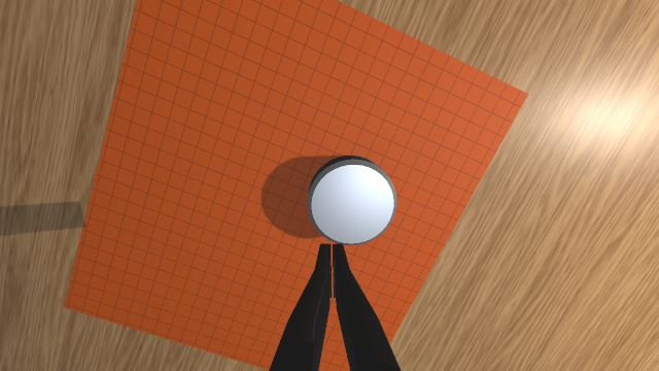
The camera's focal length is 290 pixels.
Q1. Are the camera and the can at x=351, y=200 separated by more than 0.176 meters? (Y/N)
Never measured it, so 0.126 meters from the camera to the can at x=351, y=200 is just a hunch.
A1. Y

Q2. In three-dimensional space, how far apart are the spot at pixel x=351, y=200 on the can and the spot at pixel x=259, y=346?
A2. 0.221 meters

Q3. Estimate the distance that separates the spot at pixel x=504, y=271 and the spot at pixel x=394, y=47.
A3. 0.274 meters

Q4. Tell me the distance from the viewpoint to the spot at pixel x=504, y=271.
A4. 0.332 meters

